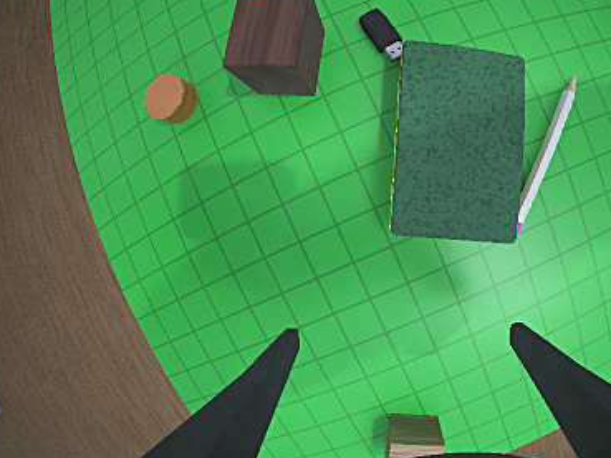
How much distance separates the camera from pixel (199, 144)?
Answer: 0.22 meters
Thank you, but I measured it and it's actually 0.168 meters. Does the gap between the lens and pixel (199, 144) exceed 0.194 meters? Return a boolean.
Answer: false
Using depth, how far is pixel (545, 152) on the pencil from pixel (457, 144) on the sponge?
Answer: 0.048 meters
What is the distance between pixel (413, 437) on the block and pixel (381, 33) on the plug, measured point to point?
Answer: 0.184 meters
